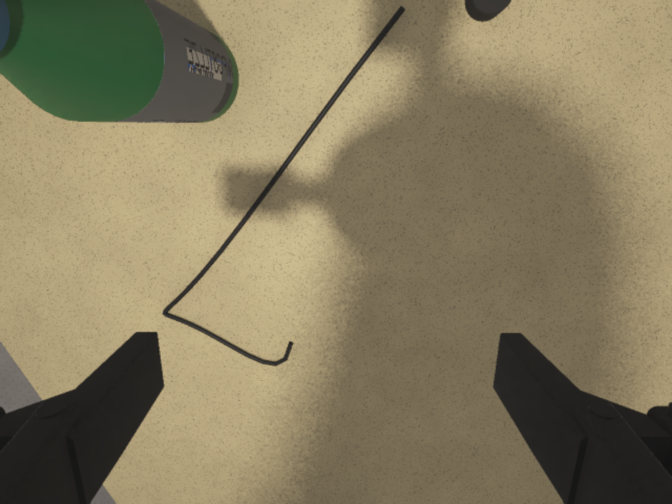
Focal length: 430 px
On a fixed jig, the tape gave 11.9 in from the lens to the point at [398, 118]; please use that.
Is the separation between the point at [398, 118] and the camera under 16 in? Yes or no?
yes

